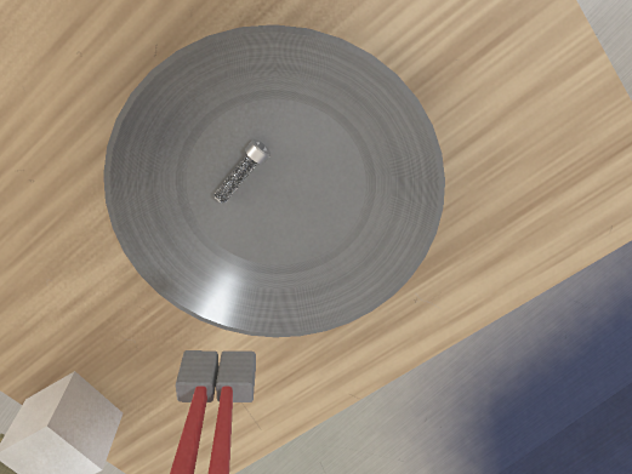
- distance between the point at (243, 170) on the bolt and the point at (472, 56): 5.1 inches
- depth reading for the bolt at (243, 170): 11.3 inches
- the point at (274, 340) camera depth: 14.2 inches
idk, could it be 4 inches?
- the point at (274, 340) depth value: 14.2 inches
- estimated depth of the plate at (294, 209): 12.2 inches
